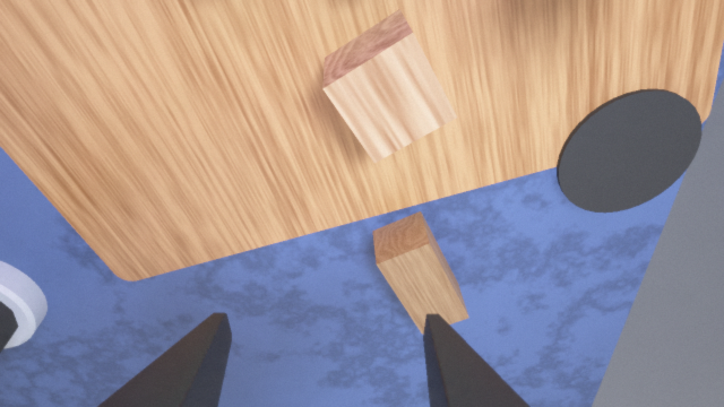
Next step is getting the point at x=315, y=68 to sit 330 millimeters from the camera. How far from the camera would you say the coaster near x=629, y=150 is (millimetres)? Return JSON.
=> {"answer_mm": 292}
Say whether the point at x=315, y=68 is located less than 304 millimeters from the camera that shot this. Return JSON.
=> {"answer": true}
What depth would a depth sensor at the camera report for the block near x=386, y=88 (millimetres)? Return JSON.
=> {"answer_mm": 212}
